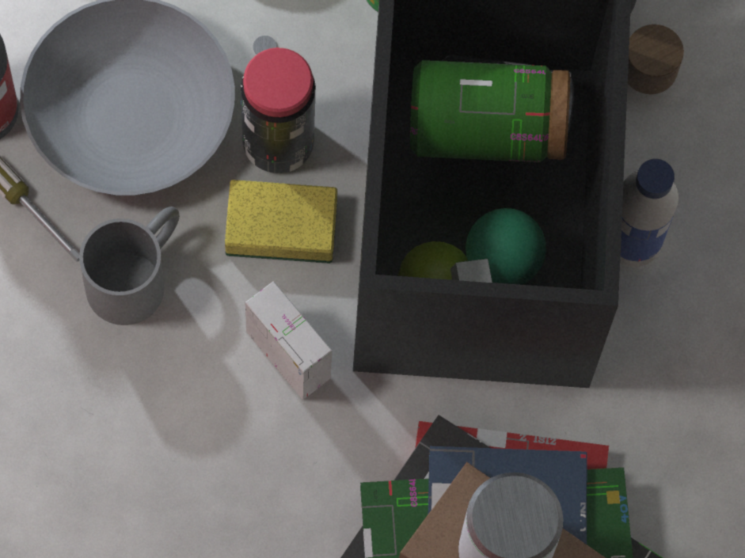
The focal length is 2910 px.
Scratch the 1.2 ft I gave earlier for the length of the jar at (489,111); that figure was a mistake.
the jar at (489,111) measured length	0.4 ft
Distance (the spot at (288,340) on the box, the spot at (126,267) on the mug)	0.6 ft
